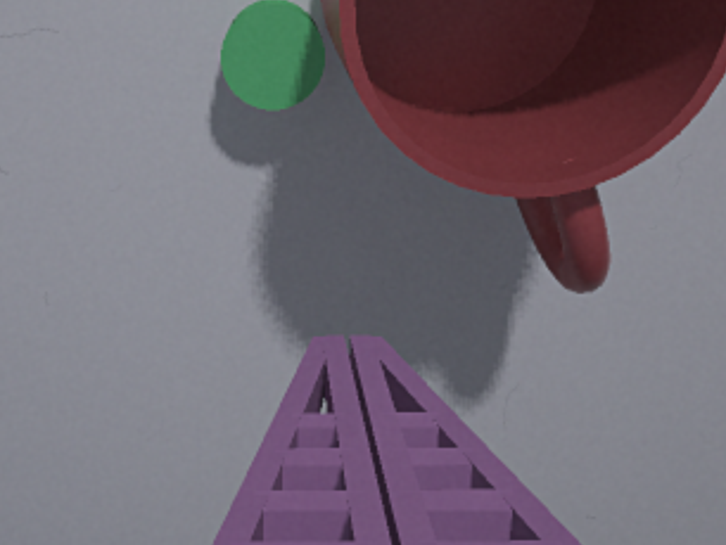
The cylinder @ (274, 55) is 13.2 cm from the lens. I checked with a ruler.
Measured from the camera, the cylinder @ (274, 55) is 13.2 cm away.
